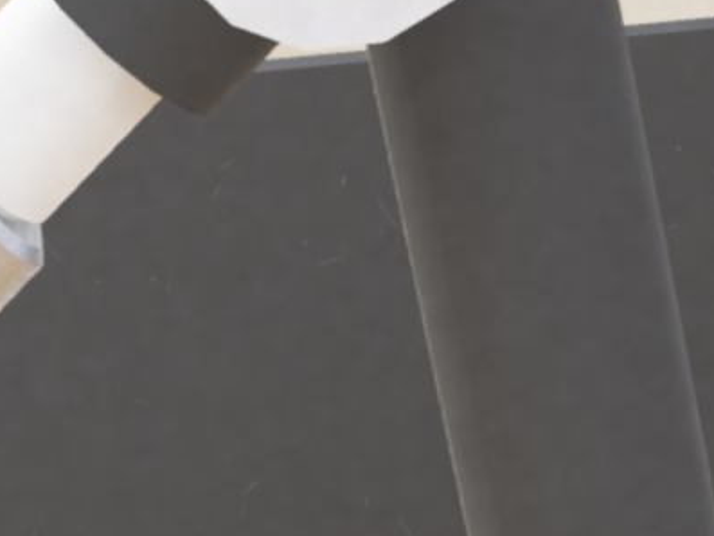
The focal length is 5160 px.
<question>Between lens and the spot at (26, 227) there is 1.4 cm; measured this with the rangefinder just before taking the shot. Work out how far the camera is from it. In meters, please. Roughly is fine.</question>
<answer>I think there's been a mix-up: it looks like 1.4 meters, not 1.4 cm.</answer>
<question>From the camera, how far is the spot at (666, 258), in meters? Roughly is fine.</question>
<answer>Its depth is about 1.5 meters.</answer>
